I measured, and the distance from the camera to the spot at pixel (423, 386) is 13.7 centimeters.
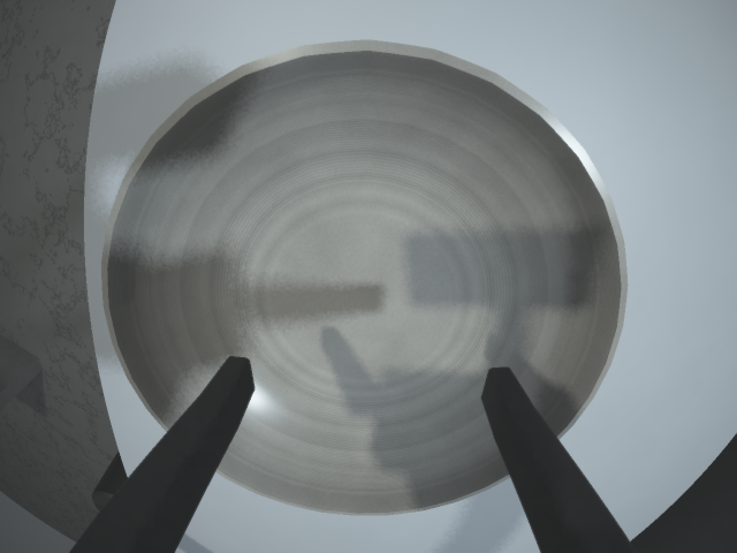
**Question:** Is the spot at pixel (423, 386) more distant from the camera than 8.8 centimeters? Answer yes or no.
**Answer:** Yes

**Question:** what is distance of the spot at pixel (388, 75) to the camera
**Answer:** 7.3 centimeters

